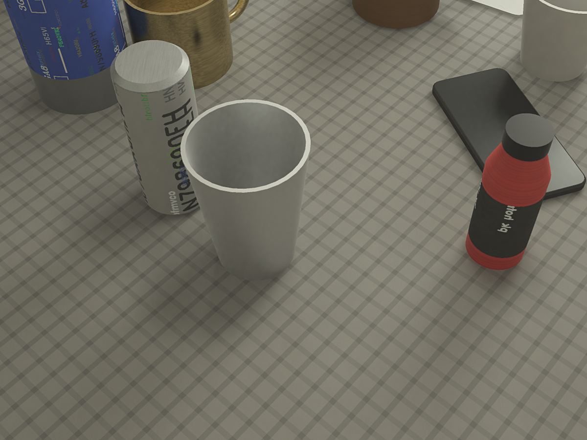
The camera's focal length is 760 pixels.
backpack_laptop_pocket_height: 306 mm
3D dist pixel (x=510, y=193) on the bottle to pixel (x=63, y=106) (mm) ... 393
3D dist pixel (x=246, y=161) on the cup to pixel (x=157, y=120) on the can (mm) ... 72
